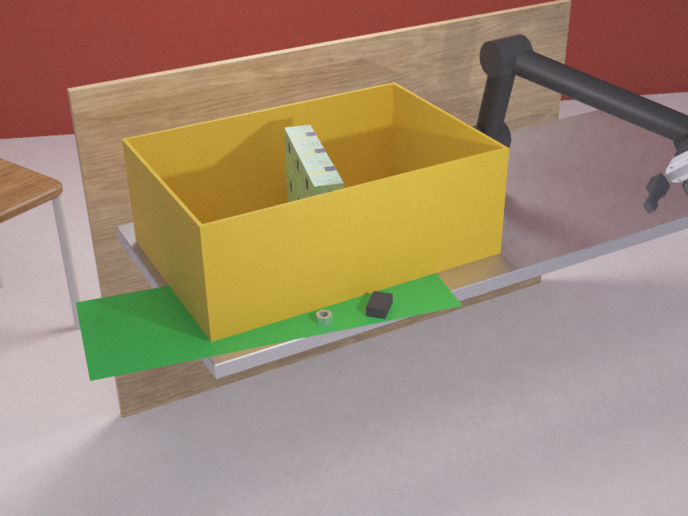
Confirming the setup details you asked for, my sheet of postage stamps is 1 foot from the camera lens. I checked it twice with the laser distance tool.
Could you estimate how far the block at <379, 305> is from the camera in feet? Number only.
5.5
